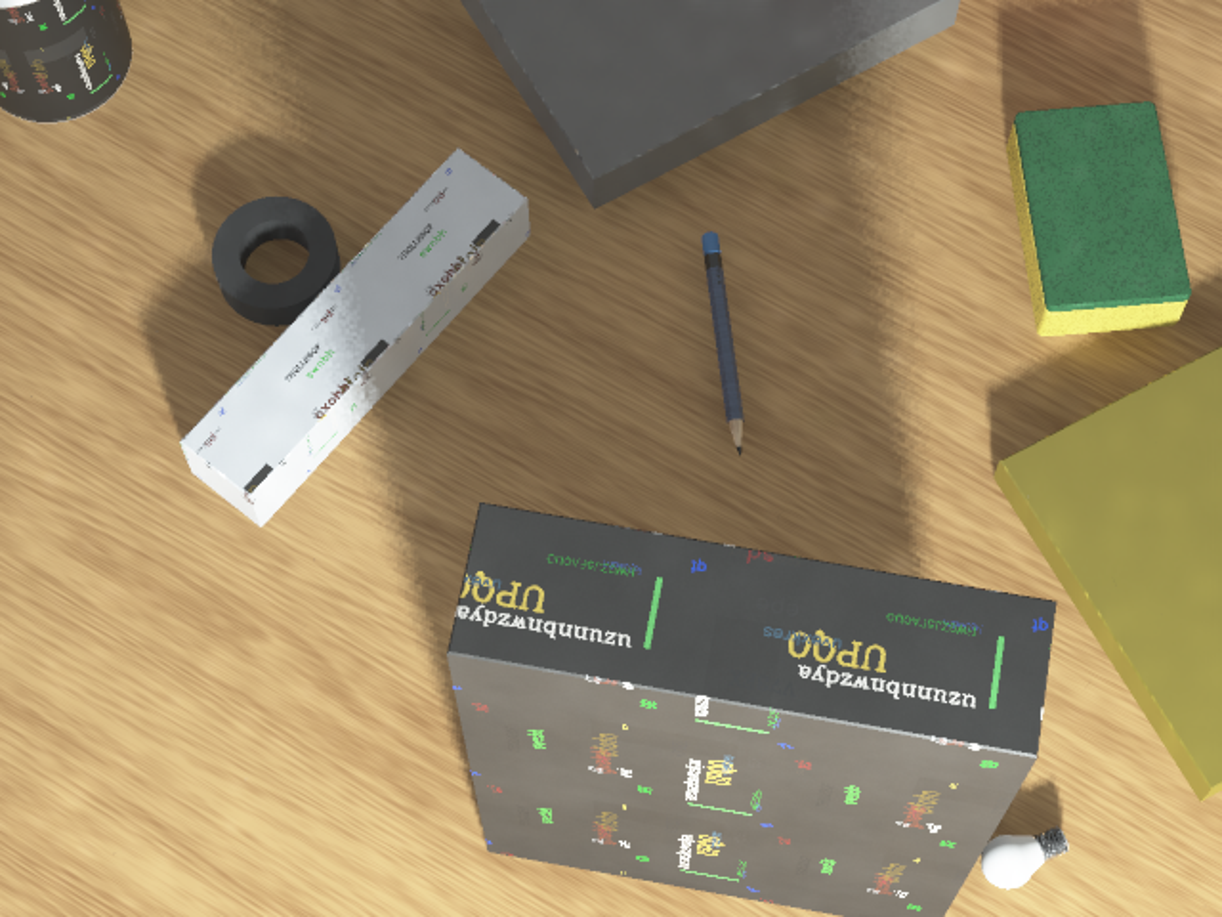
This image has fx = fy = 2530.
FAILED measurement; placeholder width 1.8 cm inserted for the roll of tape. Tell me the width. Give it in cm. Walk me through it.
Distance ≈ 115.3 cm
Edge pixels: (228, 303), (316, 210)
Apparent span = √((316 − 228)² + (303 − 210)²) = 128 px
Physical span = distance × apparent span ÷ focal length = 115.3 × 128 ÷ 2530 = 5.8 cm
